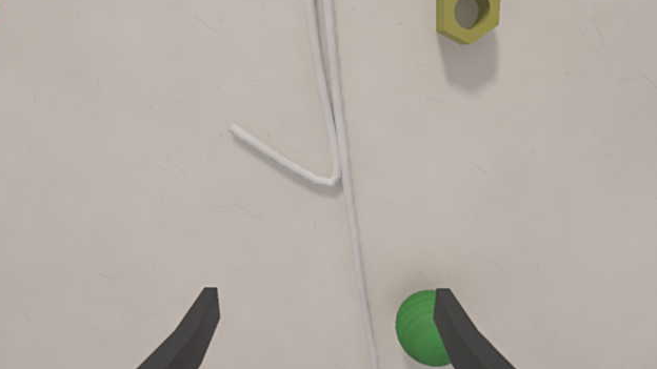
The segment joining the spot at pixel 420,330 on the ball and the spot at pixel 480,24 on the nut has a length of 7.8 in.
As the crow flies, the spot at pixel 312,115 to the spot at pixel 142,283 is 7.4 in.
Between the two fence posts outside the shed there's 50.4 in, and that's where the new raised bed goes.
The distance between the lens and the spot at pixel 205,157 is 10.2 in.
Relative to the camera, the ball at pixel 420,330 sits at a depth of 10.1 in.
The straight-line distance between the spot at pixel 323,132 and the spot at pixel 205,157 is 3.3 in.
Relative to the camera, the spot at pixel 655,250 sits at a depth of 11.4 in.
